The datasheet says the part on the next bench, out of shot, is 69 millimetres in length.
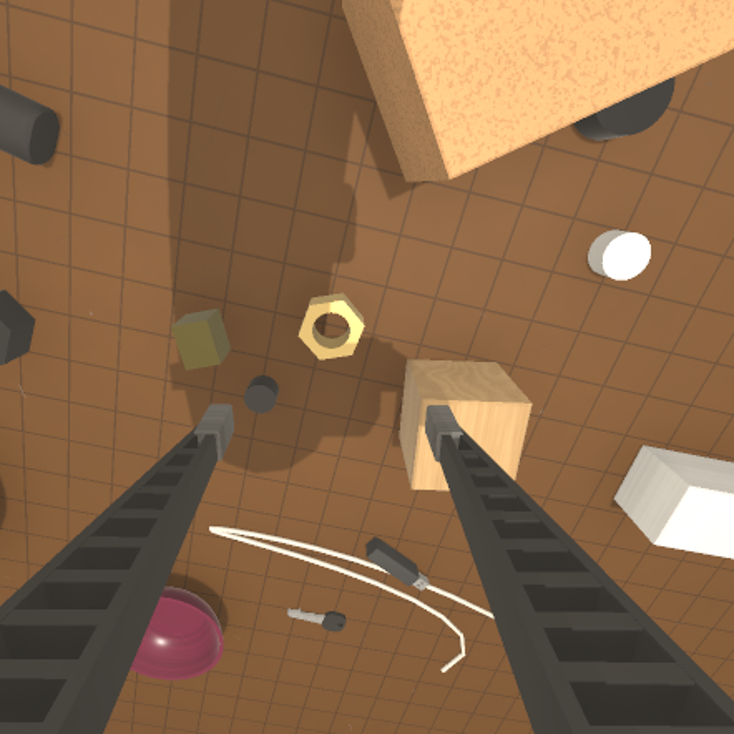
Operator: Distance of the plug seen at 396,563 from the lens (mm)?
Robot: 308 millimetres
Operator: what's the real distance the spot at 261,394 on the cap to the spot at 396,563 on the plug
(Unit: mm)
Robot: 159 millimetres
